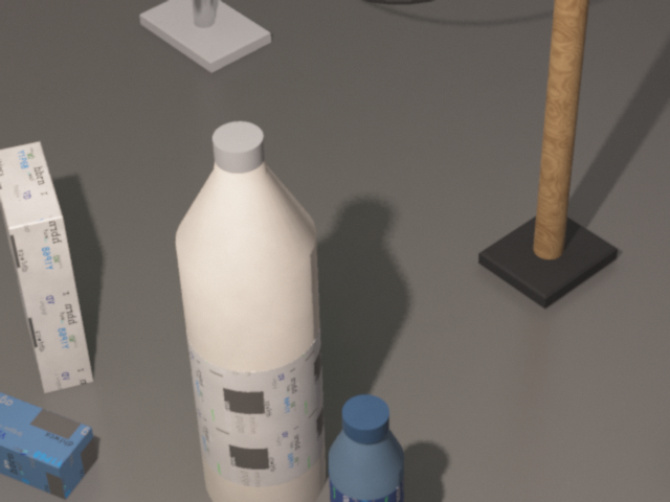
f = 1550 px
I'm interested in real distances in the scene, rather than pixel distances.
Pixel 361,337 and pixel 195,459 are 6.9in apart.
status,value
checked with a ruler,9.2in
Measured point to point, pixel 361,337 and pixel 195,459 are 9.2in apart.
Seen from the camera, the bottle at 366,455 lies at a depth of 51.8in.
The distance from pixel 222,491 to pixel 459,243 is 17.7in.
